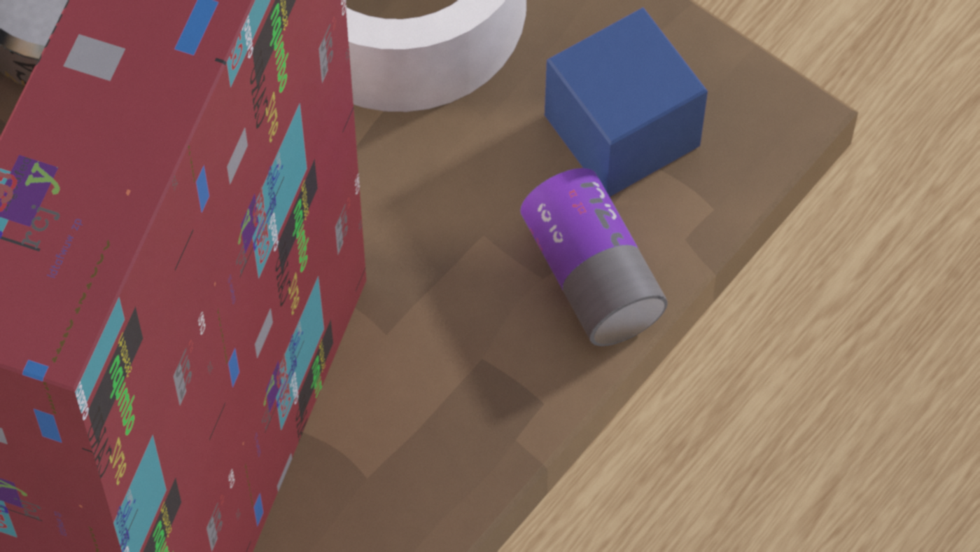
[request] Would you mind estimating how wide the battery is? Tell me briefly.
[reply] About 3.2 centimetres.
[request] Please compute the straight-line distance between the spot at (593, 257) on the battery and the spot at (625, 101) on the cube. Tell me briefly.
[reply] Roughly 6.3 centimetres in a straight line.
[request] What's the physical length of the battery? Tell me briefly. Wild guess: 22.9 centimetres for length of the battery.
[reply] Looks like 6.8 centimetres.
